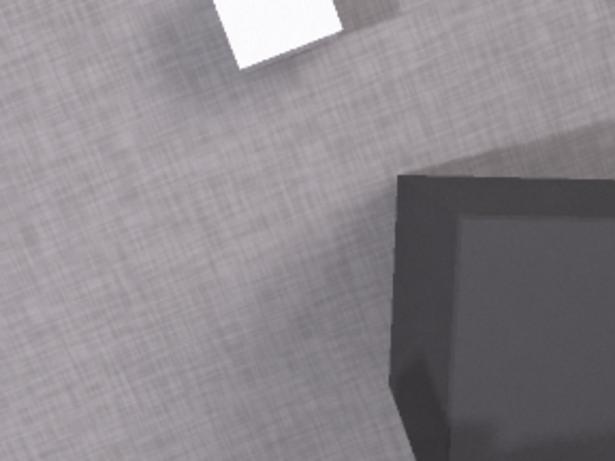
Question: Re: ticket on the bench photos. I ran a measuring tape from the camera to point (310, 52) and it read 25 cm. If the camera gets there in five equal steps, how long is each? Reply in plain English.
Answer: Going by the figure you gave, it's 5 cm.

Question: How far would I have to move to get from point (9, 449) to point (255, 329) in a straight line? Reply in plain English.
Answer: It comes to 9 cm.

